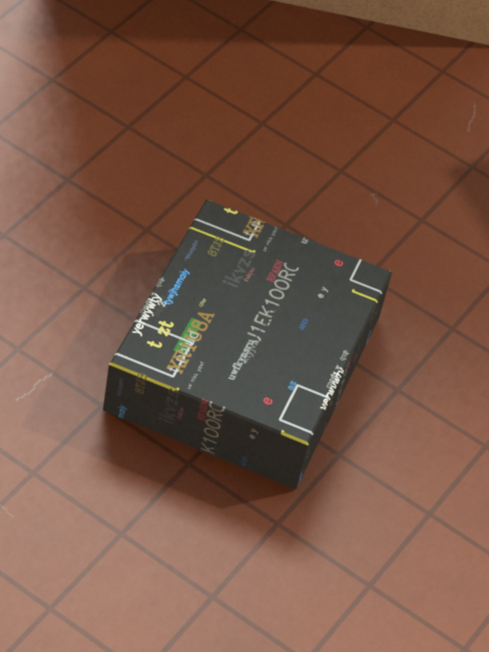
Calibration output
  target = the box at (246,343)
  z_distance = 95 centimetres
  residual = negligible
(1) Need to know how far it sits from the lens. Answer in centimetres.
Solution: 95 centimetres
